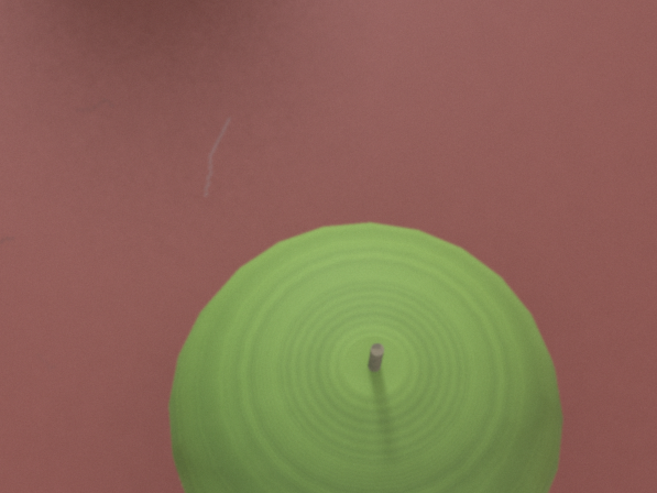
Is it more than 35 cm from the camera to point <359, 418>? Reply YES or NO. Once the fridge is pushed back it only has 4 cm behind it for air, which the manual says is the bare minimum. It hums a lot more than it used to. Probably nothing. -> NO
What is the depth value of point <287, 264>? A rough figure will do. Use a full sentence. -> Seen from the camera, point <287, 264> lies at a depth of 32 cm.
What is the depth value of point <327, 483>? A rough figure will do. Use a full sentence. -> The distance from the camera to point <327, 483> is 30 cm.
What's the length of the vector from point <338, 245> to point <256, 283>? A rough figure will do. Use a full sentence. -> A string stretched from point <338, 245> to point <256, 283> would measure 2 cm.
